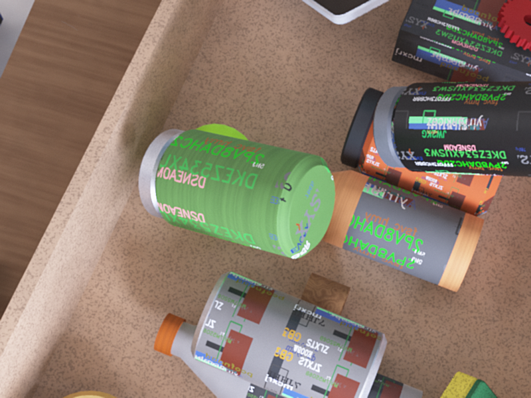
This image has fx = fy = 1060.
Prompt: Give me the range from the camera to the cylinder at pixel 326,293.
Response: ~815 mm

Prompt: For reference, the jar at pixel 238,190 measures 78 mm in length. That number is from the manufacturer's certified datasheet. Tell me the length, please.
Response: 78 mm

